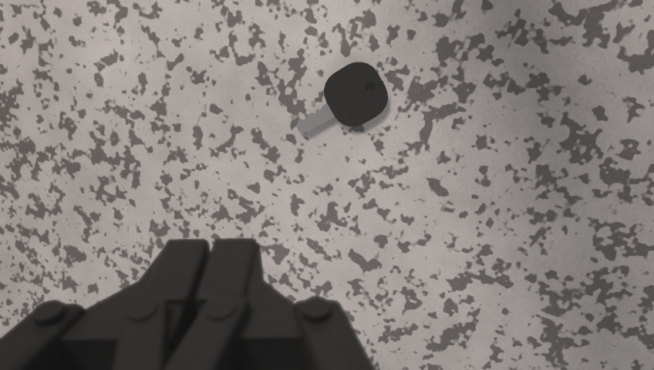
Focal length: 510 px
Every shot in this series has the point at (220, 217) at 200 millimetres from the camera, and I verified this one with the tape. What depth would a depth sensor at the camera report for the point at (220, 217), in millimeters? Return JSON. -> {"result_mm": 200}
